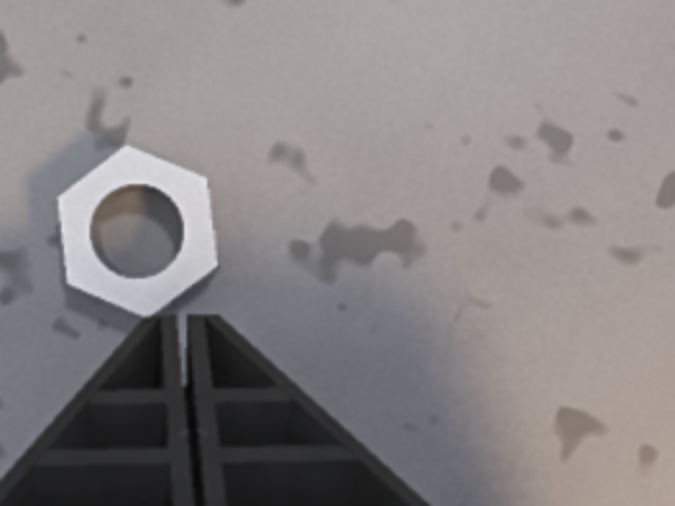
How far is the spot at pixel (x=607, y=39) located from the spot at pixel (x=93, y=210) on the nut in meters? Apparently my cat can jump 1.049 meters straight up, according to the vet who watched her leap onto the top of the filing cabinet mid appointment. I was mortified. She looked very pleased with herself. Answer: 0.07
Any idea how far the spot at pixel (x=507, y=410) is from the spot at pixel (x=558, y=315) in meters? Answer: 0.014
